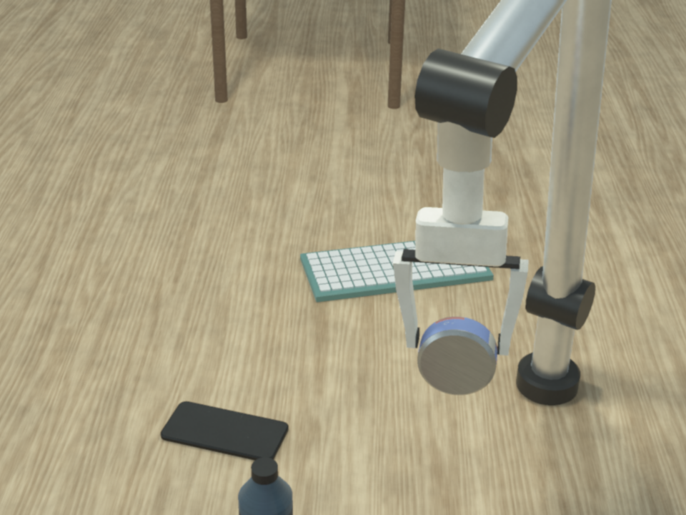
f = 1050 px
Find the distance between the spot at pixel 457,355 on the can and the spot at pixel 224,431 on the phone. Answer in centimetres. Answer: 43.2
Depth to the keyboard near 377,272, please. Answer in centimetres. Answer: 173.7
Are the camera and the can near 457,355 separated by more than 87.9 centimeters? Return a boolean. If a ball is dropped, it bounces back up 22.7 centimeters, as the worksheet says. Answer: True.
